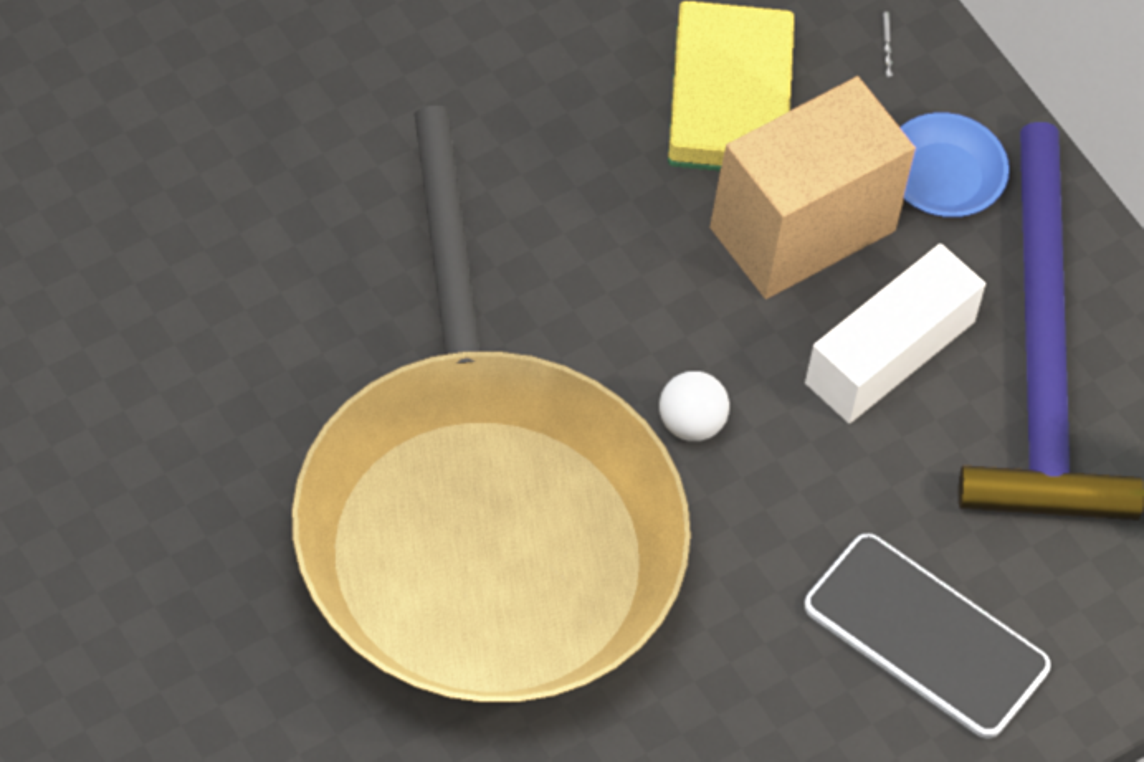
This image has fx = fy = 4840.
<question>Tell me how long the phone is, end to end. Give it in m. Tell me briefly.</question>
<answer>Maybe 0.14 m.</answer>
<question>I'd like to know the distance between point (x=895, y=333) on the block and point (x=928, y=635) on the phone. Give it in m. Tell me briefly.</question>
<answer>Around 0.19 m.</answer>
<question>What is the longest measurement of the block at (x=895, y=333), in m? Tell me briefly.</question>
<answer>About 0.12 m.</answer>
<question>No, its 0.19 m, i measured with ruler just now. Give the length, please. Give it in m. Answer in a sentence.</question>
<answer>The stated value is 0.19 m.</answer>
